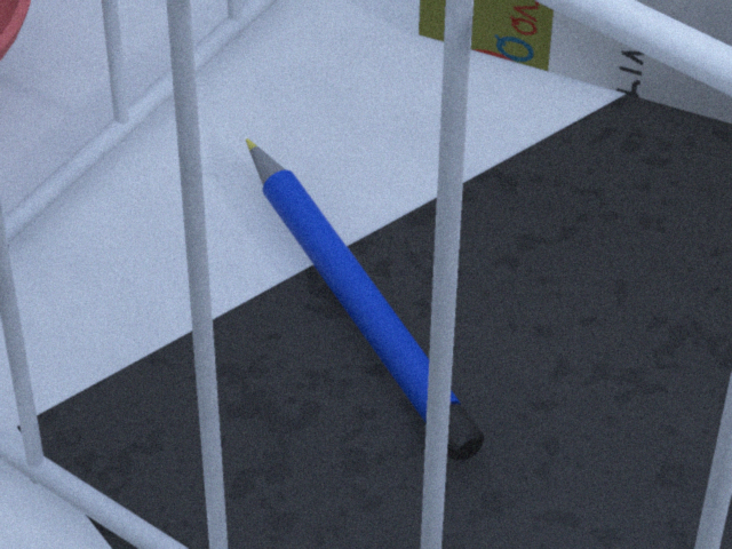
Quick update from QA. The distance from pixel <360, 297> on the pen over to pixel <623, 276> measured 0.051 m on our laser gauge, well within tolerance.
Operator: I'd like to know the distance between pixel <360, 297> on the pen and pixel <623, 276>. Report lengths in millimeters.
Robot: The direct distance between pixel <360, 297> on the pen and pixel <623, 276> works out to 51 mm.
